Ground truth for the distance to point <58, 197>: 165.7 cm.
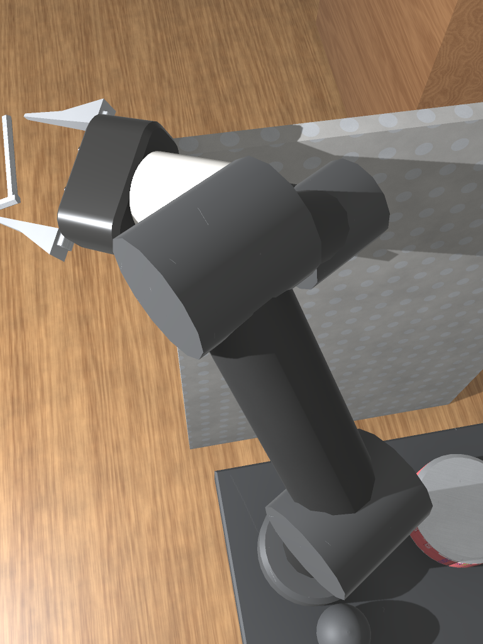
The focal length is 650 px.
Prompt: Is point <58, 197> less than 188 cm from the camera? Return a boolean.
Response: True

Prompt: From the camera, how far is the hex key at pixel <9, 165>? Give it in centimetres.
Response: 55.6

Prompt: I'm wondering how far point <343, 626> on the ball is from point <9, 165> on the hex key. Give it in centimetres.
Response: 45.4

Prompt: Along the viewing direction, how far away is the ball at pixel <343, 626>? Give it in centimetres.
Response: 46.2

